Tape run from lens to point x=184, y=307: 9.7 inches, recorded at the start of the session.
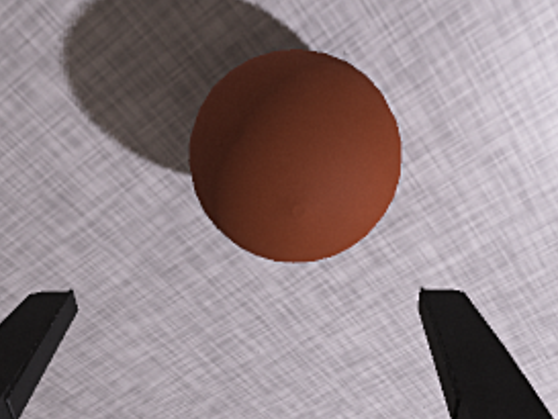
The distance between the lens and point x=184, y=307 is 9.7 inches.
